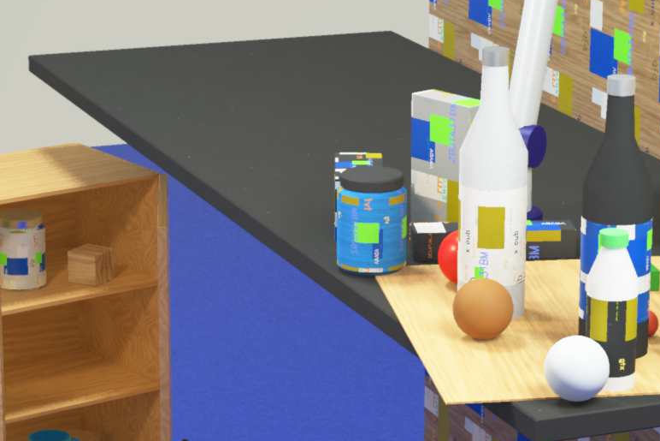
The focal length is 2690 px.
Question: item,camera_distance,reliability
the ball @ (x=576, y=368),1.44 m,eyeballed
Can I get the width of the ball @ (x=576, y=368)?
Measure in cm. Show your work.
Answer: Depth: about 272.2 cm
Edge pixels: (545, 368), (609, 368)
Size in the image = 609 - 545 = 64 px
Actual size = depth * size in the image / focal length = 272.2 * 64 / 2690 = 6.5 cm
